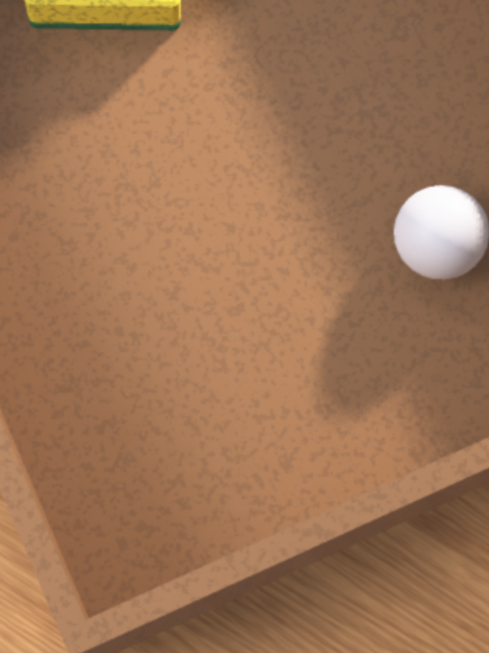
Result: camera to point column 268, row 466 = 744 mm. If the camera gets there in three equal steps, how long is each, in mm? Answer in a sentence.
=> Going by the figure you gave, it's 248 mm.
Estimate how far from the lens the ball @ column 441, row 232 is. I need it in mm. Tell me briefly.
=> 730 mm.
